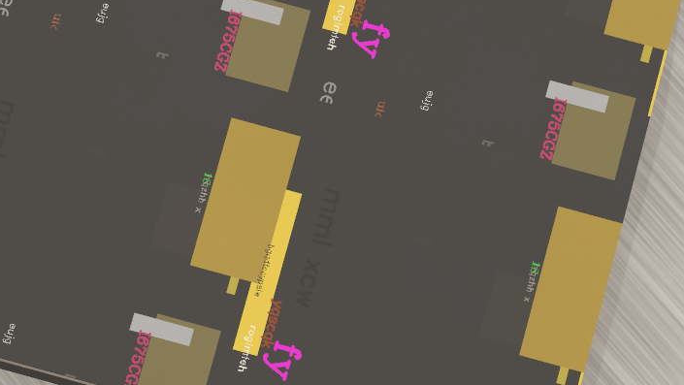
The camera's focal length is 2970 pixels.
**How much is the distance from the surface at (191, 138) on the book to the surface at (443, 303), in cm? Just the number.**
6.1

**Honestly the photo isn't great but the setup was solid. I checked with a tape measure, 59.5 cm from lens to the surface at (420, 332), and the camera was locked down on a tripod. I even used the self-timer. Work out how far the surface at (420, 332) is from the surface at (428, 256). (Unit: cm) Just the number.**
1.5

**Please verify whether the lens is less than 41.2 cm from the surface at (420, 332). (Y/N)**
N

